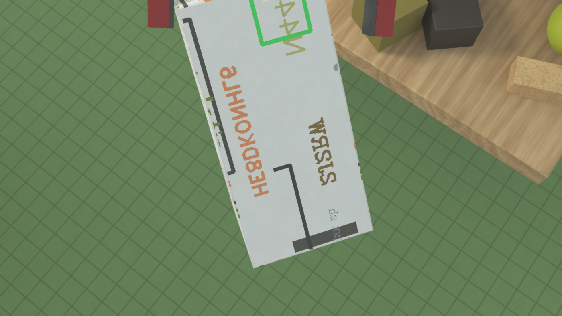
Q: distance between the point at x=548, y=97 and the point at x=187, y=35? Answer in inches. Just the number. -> 19
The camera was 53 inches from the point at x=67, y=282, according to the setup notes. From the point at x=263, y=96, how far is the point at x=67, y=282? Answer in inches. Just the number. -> 48
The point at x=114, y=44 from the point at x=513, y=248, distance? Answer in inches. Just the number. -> 43
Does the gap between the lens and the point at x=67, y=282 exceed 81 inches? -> no
